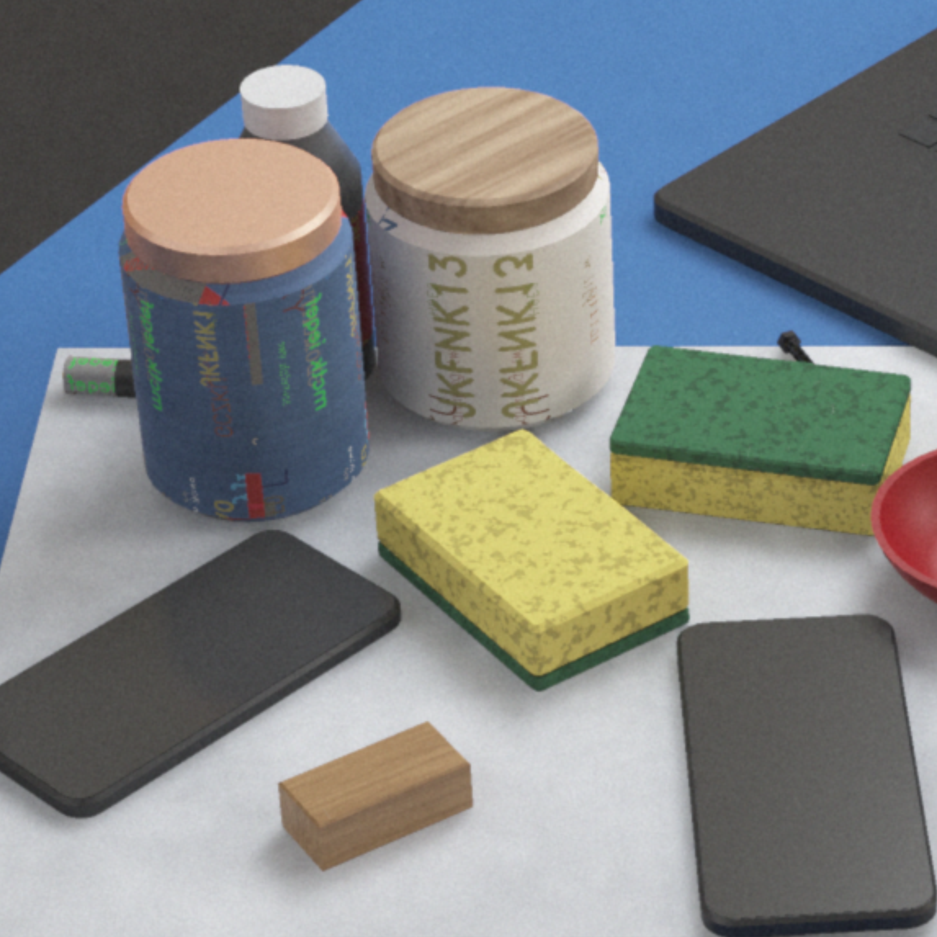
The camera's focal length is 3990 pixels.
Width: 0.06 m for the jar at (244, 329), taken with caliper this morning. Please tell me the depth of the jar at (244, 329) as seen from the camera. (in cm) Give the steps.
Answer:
Actual size ≈ 6.0 cm (from the question)
Edges: (129, 344), (358, 316)
Apparent size = √((358 - 129)² + (344 - 316)²) = 231 px
Distance = focal length · actual size / apparent size = 3990 · 6.0 / 231 = 103.6 cm
